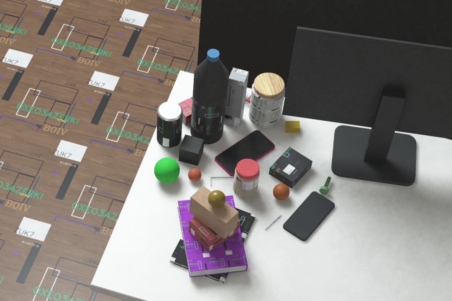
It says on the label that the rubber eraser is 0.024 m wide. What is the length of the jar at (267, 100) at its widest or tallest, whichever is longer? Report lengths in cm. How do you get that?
Distance ≈ 279.4 cm
Edge pixels: (262, 127), (271, 72)
Size in pixels = √((271 - 262)² + (127 - 72)²) = 56 px
Focal length ≈ 1050 px
Physical size = distance · size in pixels / focal length = 279.4 · 56 / 1050 = 14.9 cm
